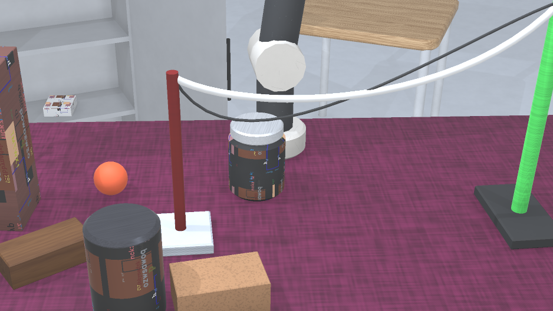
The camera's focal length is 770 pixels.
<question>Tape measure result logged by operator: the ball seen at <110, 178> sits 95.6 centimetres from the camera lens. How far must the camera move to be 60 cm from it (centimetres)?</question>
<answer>That would be 35.6 cm.</answer>
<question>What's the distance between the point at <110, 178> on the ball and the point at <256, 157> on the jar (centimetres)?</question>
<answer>Straight line: 18.5 cm.</answer>
